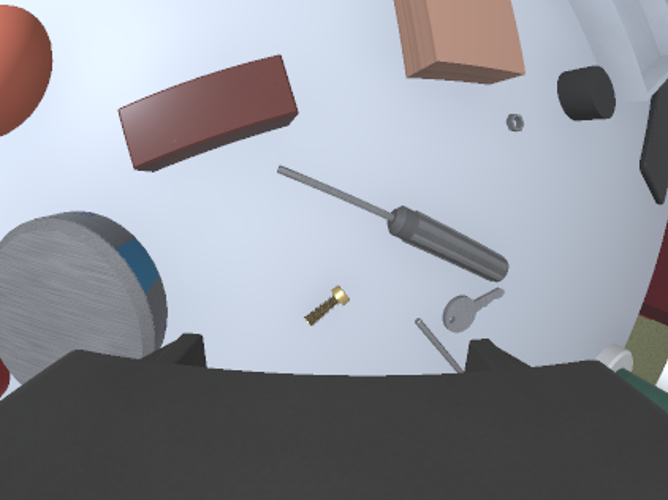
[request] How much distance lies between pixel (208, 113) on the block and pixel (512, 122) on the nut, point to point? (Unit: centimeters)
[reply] 15.6 cm
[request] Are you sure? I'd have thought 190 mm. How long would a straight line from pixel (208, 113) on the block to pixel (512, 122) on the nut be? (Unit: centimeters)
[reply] 15.6 cm
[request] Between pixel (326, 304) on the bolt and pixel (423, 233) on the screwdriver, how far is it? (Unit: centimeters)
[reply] 5.5 cm
